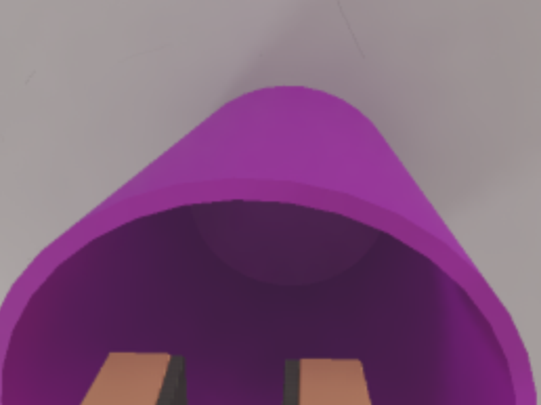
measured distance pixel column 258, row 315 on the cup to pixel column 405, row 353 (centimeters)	4.8
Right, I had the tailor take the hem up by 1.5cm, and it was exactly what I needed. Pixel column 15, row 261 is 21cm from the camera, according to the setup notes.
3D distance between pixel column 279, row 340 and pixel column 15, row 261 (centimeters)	8.3
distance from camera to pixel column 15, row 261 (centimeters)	21
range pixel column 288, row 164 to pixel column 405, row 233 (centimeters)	1.9
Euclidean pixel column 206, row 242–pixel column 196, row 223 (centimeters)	0.6
